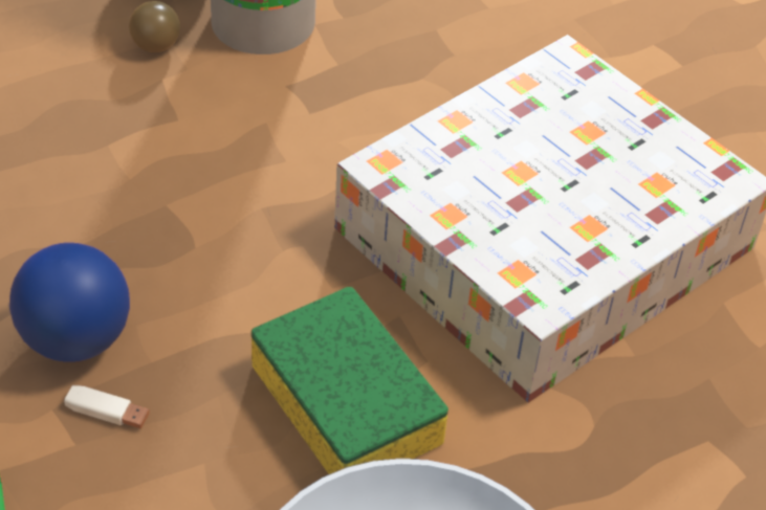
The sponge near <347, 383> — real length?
Approximately 10.9 cm
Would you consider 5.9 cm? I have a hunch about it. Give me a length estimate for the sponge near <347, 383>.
Approximately 10.9 cm
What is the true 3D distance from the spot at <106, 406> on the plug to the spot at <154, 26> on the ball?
Approximately 31.5 cm
